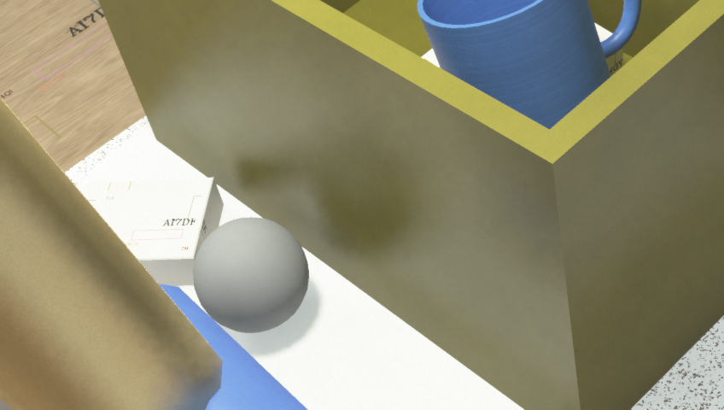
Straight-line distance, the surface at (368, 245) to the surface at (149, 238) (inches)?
6
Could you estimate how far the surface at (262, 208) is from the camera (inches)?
33.3
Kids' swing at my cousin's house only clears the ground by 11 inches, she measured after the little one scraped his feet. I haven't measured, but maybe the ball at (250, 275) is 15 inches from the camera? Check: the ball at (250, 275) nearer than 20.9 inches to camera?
No.
